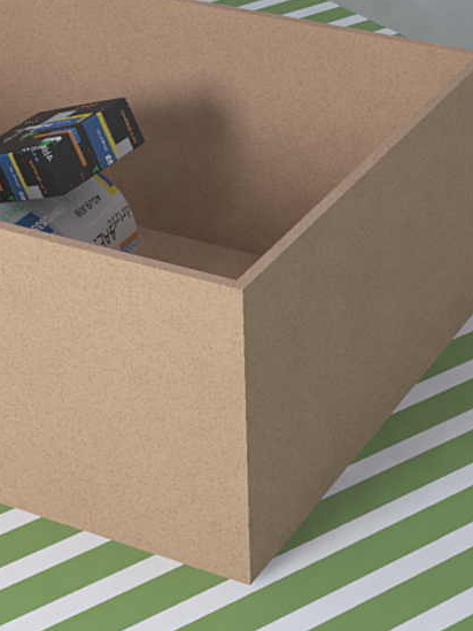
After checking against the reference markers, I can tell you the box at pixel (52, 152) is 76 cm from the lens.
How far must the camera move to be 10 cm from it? 66 cm.
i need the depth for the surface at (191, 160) About 88 cm.
